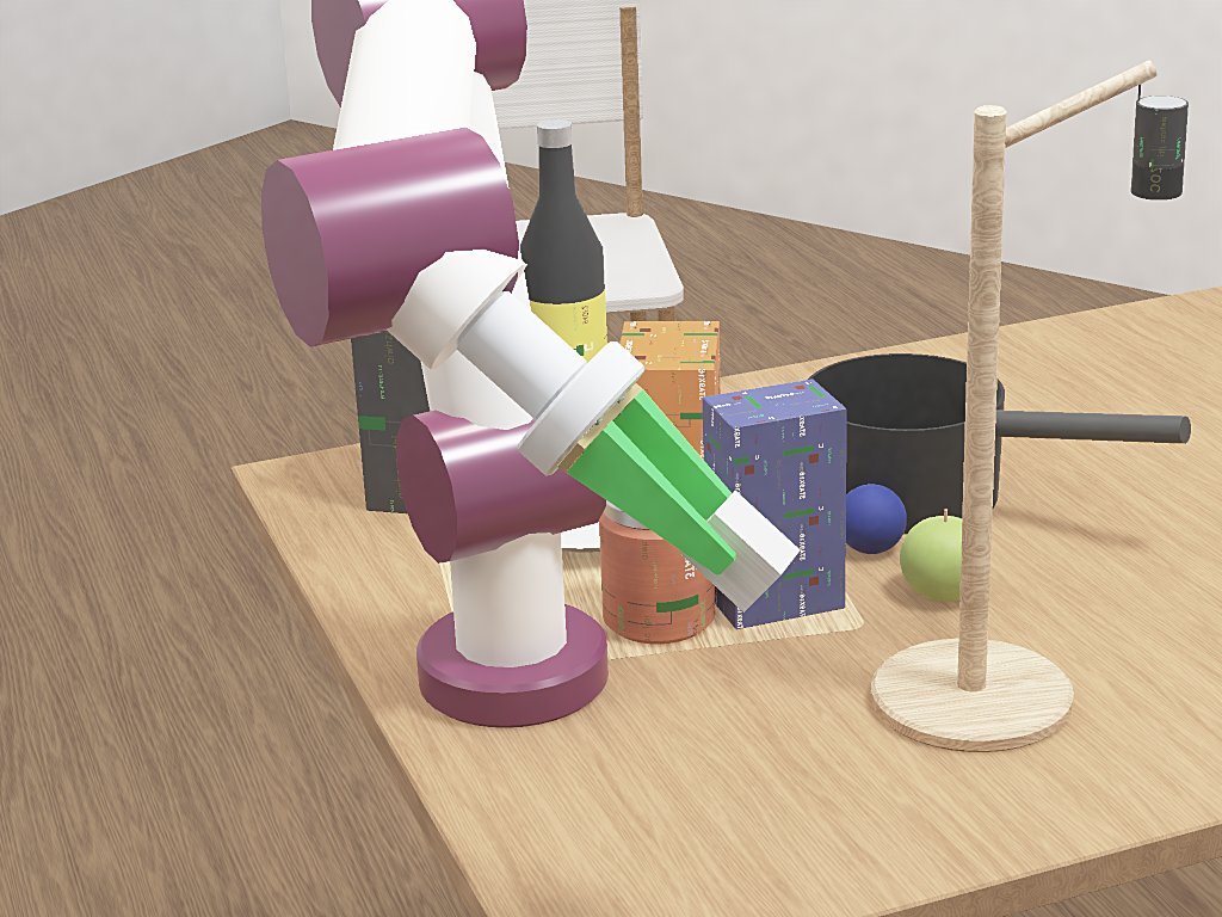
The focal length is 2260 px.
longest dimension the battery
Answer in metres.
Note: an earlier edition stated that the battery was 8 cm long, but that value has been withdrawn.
0.07

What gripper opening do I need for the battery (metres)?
0.03

